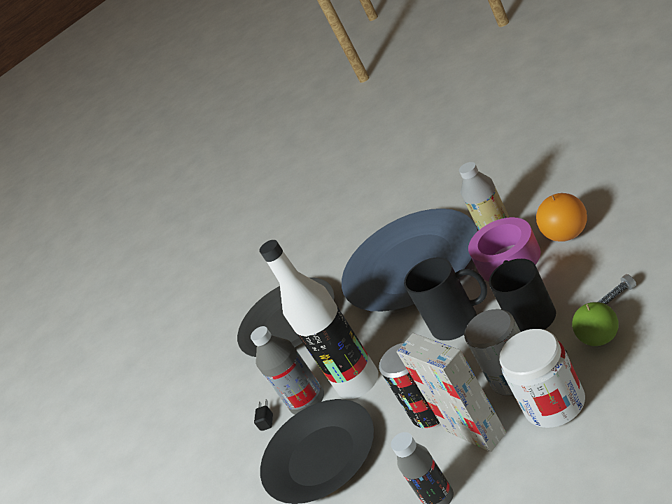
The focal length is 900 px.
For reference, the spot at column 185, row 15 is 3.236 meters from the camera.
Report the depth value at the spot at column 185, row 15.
3.236 meters.
